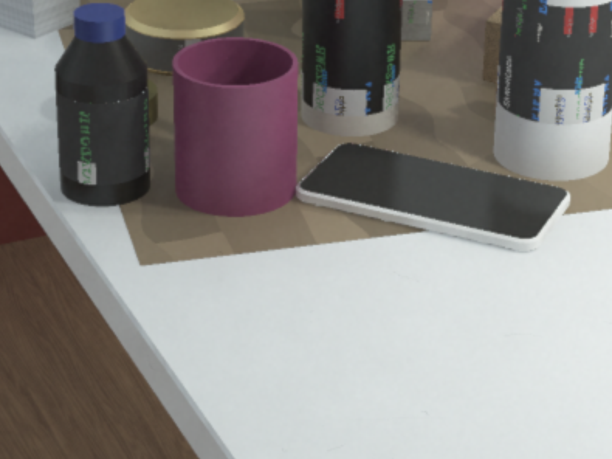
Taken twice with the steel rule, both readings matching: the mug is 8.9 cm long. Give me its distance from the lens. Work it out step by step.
Real span = 8.9 cm (your figure)
Endpoints: (234, 37), (234, 216)
Apparent span = 216 − 37 = 179 px
Focal length ≈ 1900 px
Depth = focal length × real span / apparent span = 1900 × 8.9 / 179 = 94.5 cm
